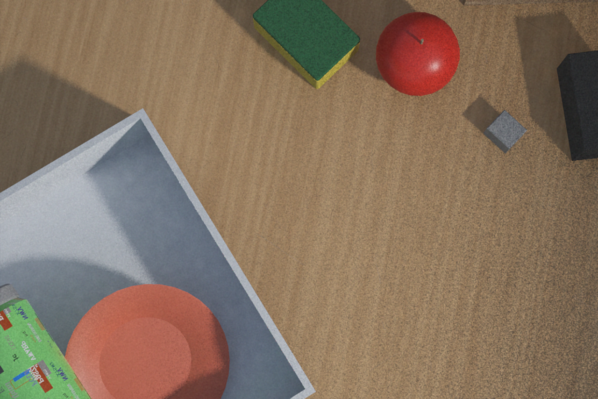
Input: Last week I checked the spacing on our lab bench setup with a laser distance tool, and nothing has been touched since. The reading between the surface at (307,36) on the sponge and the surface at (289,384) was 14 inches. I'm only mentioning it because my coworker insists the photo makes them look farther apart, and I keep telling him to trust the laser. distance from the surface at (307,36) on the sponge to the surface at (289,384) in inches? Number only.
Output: 14
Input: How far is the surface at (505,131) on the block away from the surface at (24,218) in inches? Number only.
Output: 19.8
